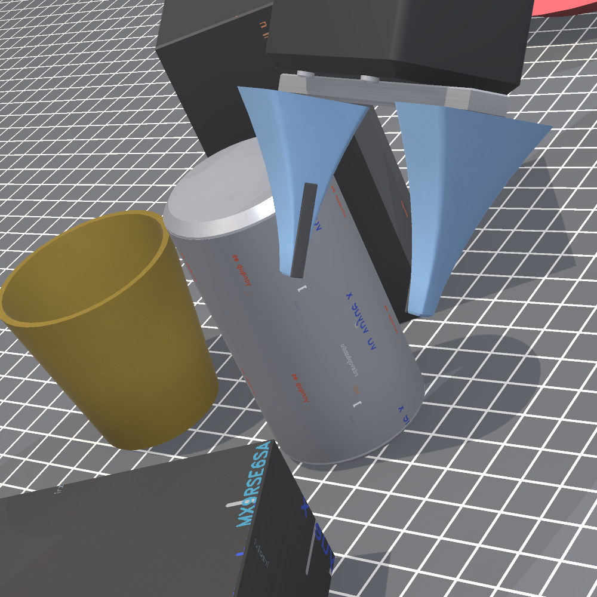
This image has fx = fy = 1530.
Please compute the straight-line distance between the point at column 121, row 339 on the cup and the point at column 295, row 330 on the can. approx. 9.7 centimetres
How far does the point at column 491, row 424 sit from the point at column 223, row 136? approx. 16.1 centimetres
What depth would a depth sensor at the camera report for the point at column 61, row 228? approx. 89.9 centimetres
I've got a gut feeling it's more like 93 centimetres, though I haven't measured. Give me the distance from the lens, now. approx. 89.9 centimetres
